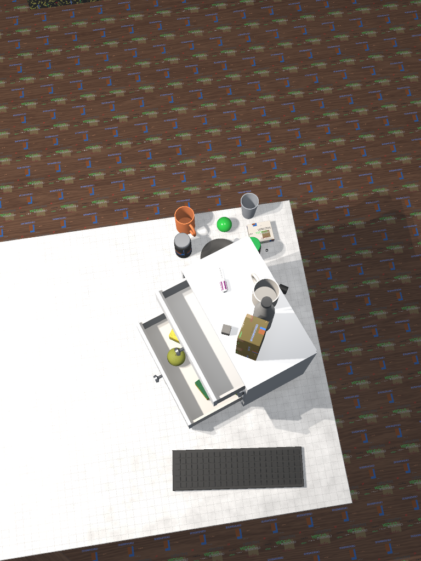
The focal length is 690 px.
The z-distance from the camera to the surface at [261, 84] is 11.9 ft.
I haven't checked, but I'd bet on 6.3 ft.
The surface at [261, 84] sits 11.9 ft from the camera.
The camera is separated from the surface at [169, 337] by 7.9 ft.
